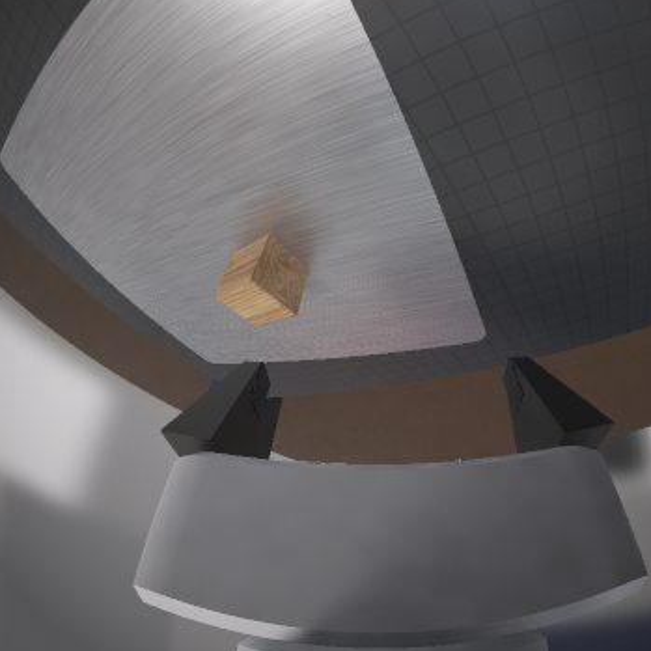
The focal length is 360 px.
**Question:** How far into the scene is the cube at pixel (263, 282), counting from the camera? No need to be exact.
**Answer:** around 0.2 m

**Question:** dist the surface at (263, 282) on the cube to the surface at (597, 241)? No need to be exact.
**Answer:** around 0.2 m

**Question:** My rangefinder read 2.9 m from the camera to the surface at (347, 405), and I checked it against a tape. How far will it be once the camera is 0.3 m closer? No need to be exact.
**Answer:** 2.6 m

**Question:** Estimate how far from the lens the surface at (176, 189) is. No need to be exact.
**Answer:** around 0.2 m

